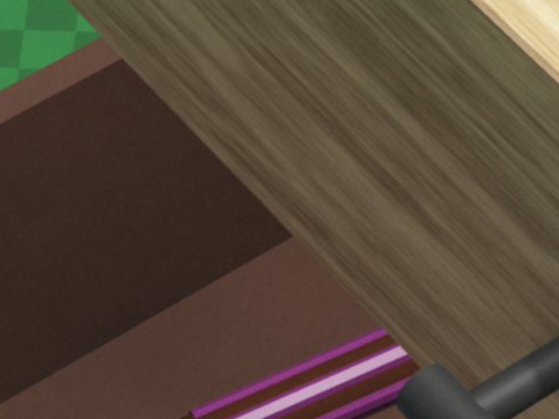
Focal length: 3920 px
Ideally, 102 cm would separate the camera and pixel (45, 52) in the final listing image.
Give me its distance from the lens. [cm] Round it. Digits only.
115
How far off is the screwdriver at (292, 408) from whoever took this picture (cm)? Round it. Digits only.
88
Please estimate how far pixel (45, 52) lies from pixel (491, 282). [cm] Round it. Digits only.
46
